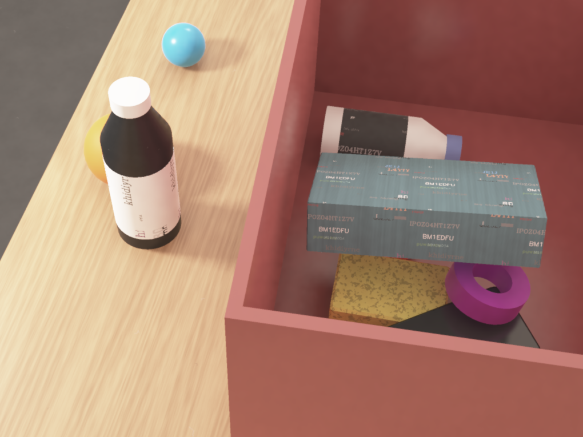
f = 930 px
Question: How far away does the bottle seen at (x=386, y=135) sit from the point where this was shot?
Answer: 808 mm or so.

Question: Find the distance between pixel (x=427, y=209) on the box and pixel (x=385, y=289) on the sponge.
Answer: ~105 mm

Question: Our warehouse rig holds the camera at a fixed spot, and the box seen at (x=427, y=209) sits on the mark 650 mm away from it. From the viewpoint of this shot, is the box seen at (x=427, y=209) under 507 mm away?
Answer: No

